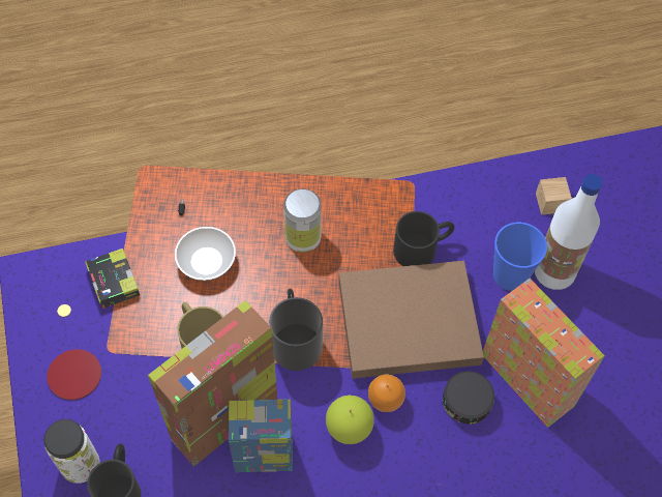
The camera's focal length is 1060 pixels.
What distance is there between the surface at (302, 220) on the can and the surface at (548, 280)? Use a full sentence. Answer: In the real scene, the surface at (302, 220) on the can and the surface at (548, 280) are separated by 1.5 feet, point to point.
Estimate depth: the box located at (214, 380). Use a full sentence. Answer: Relative to the camera, the box located at (214, 380) sits at a depth of 5.1 feet.
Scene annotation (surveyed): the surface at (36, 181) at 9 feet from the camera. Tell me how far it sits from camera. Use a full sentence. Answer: Measured from the camera, the surface at (36, 181) is 9 feet away.
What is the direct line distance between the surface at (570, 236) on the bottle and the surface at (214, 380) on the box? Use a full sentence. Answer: Measured point to point, the surface at (570, 236) on the bottle and the surface at (214, 380) on the box are 2.1 feet apart.
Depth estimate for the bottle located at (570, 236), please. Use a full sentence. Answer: The range from the camera to the bottle located at (570, 236) is 5.7 feet.
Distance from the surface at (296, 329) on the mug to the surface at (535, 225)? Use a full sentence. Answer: The surface at (296, 329) on the mug and the surface at (535, 225) are 1.6 feet apart.
